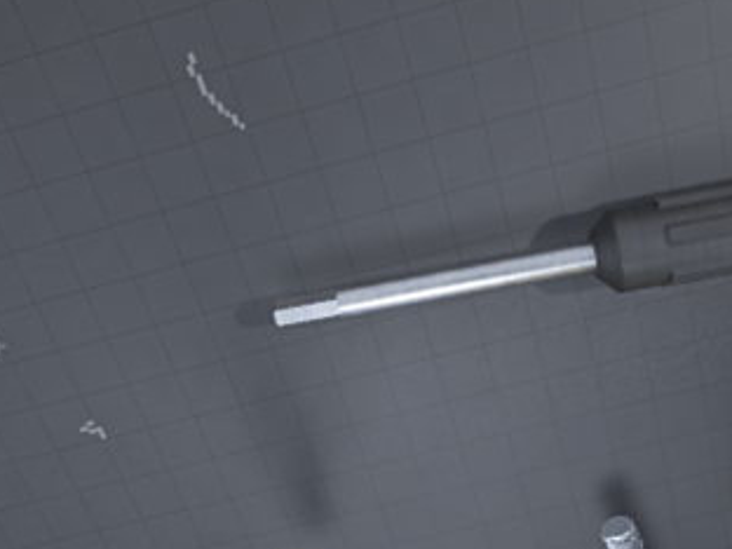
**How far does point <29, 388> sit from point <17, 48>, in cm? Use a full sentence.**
From point <17, 48> to point <29, 388> it is 5.4 cm.

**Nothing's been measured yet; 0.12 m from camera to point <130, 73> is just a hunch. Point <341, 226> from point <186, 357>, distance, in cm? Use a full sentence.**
The straight-line distance between point <341, 226> and point <186, 357> is 3.5 cm.

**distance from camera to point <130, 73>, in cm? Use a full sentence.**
The z-distance from the camera to point <130, 73> is 11 cm.

